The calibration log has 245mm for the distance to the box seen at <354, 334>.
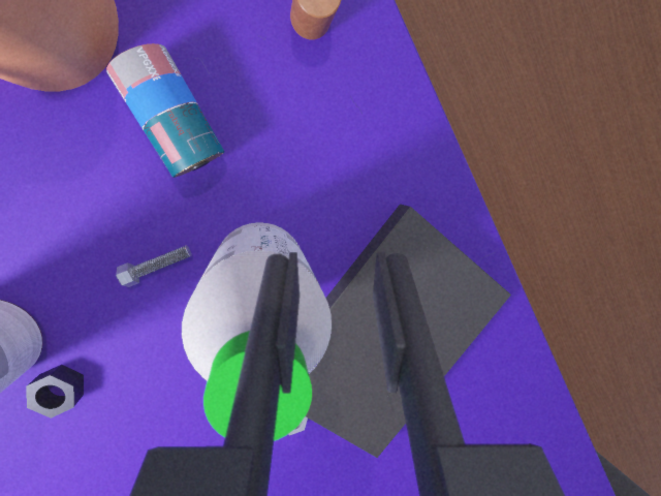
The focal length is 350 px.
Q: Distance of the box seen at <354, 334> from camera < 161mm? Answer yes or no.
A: no
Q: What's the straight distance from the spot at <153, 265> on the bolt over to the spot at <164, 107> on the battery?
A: 94mm
